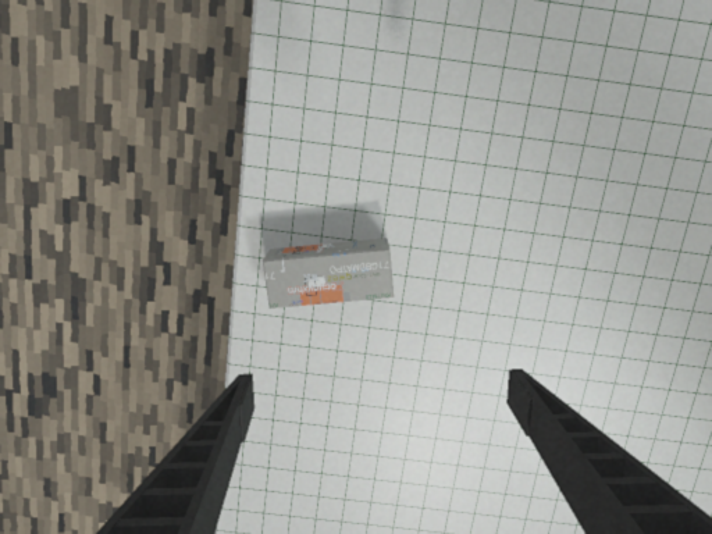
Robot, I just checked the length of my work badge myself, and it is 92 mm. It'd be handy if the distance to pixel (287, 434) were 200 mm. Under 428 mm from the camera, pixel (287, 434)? Yes.
